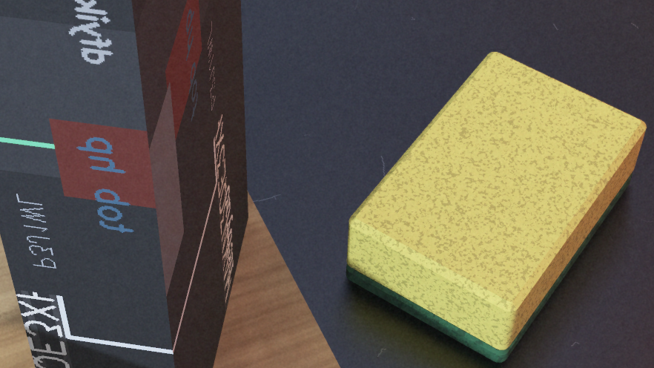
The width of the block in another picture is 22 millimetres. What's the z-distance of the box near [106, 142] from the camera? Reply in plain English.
Estimated at 286 millimetres.
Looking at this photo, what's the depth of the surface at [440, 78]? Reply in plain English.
The depth is 495 millimetres.
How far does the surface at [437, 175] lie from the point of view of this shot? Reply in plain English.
I'd estimate 428 millimetres.
